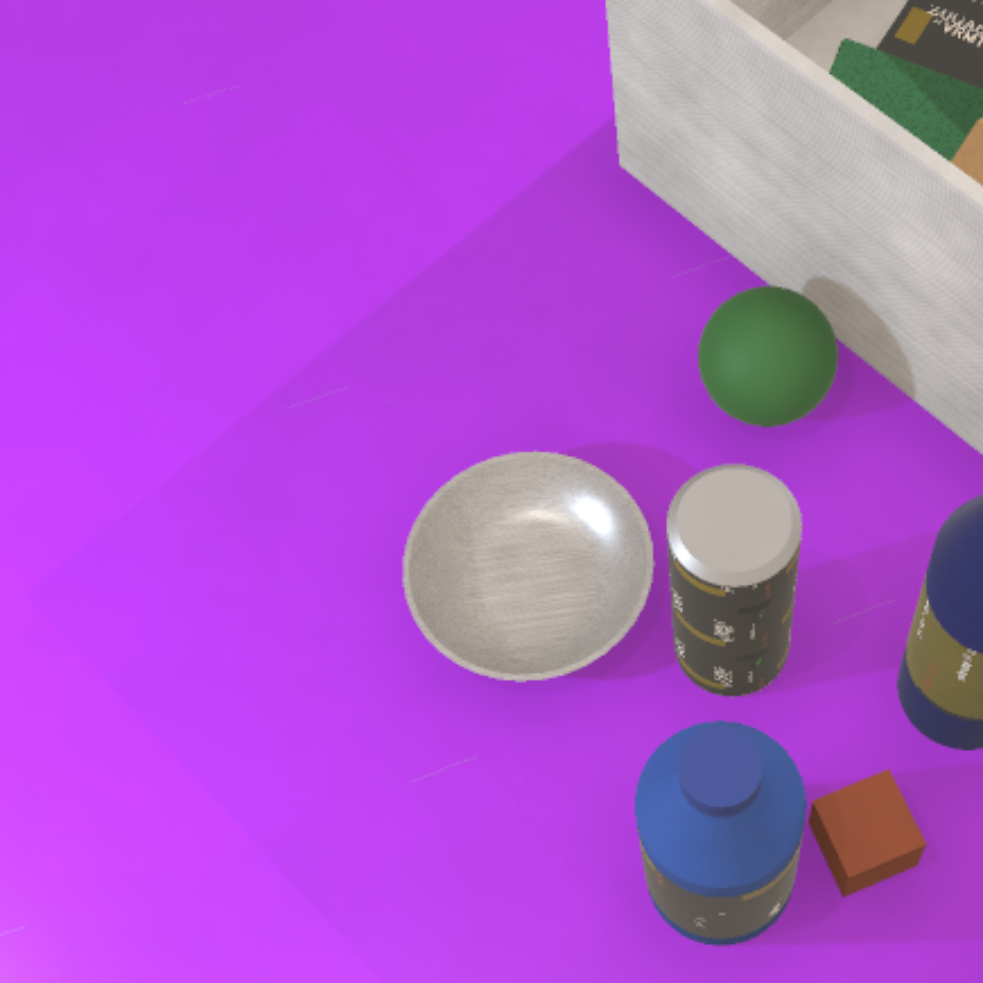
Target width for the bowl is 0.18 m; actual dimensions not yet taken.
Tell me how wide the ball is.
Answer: 0.064 m
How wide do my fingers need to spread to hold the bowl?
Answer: 0.114 m
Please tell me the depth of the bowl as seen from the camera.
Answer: 0.786 m
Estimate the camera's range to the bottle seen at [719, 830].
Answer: 0.602 m
